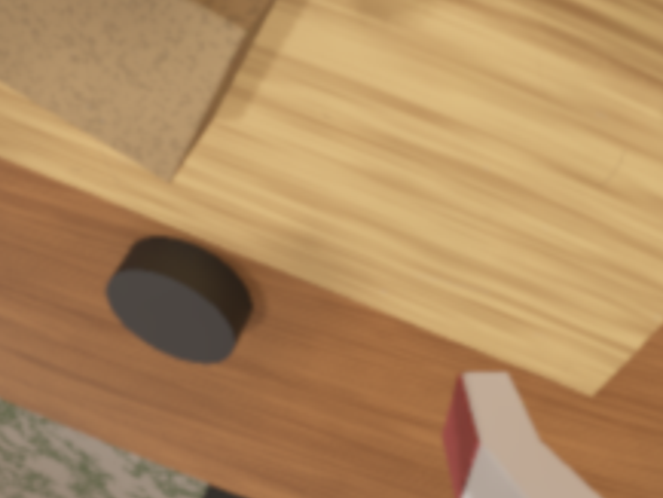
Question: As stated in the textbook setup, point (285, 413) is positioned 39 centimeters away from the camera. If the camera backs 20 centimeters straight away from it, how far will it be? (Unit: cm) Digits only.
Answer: 59

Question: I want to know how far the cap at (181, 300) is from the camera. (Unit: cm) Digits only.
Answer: 30

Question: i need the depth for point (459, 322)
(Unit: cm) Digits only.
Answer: 29

